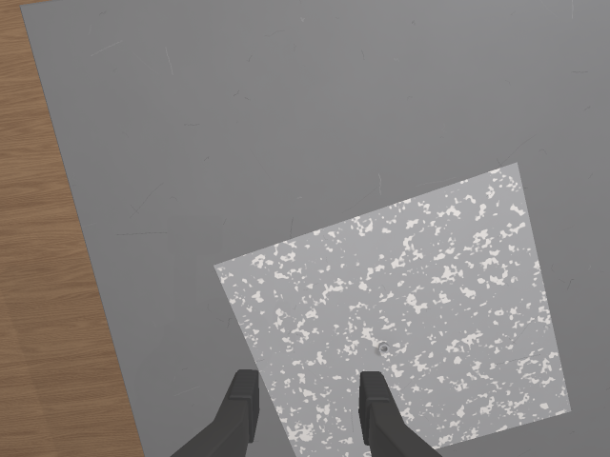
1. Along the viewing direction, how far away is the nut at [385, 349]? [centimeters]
The range from the camera to the nut at [385, 349] is 36.4 centimetres.
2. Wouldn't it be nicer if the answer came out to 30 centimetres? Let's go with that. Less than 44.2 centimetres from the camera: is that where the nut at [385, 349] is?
Yes
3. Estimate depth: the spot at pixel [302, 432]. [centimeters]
Along the camera's viewing axis, the spot at pixel [302, 432] is 39 centimetres out.
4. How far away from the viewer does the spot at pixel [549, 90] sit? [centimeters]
The depth of the spot at pixel [549, 90] is 30.9 centimetres.
